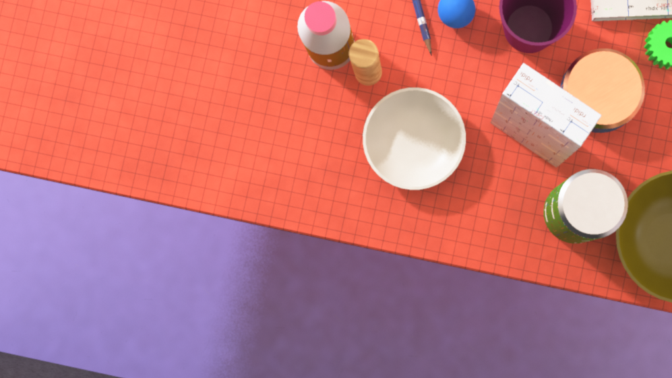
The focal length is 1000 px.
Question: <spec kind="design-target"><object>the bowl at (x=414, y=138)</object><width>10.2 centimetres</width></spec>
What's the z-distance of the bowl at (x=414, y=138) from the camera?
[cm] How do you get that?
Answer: True size ≈ 10.7 cm
Edges: (362, 138), (465, 138)
Size in pixels = 465 - 362 = 103 px
Depth = focal length × true size / size in pixels = 1000 × 10.7 / 103 = 103.9 cm
